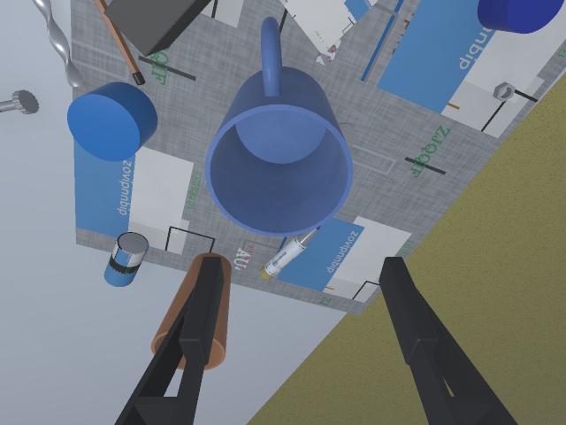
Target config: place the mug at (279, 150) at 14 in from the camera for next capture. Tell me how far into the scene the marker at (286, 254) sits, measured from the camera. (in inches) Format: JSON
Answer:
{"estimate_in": 14}
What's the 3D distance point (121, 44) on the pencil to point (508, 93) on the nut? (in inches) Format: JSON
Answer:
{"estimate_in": 13}
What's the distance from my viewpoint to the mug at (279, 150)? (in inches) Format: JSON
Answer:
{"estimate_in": 11}
